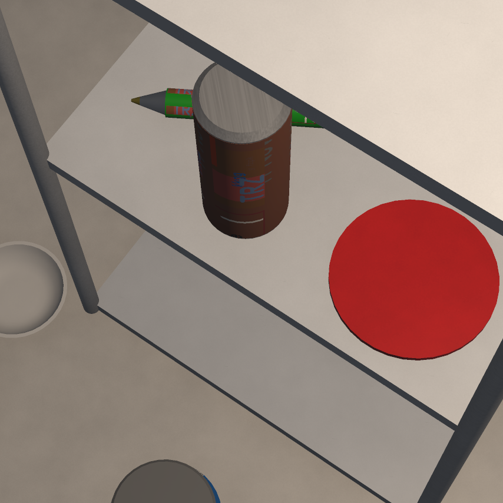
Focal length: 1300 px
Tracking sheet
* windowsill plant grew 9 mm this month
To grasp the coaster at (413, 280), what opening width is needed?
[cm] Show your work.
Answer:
Distance from the camera: about 77.8 cm
Edges: (330, 260), (496, 299)
Span in the image = sqrt((496 - 330)^2 + (299 - 260)^2) = 171 px
Physical span = distance from the camera * span in the image / focal length = 77.8 * 171 / 1300 = 10.2 cm
